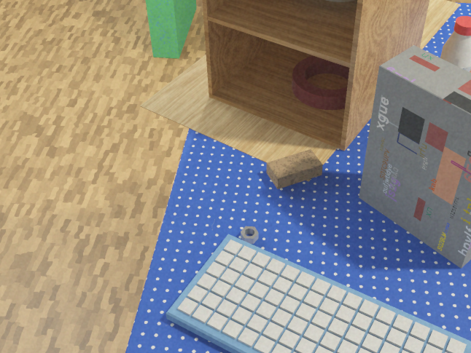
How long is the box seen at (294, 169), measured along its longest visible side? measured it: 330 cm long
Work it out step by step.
330 cm can't be right, so I'll go by the picture.
Distance ≈ 84.0 cm
Edges: (269, 176), (319, 160)
Span in the image = √((319 - 269)² + (176 - 160)²) = 52 px
Focal length ≈ 630 px
Real span = distance · span in the image / focal length = 84.0 · 52 / 630 = 6.9 cm
